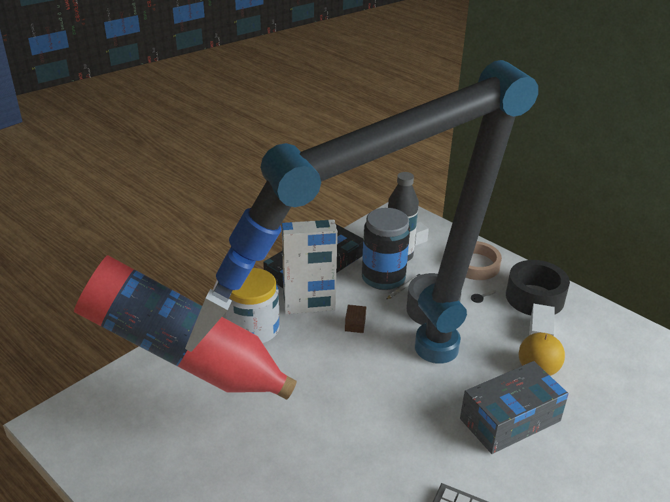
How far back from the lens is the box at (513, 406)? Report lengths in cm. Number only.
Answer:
110.8
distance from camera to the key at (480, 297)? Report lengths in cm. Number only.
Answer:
140.1
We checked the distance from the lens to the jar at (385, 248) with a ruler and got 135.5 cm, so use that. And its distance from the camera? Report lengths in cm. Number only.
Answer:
135.5
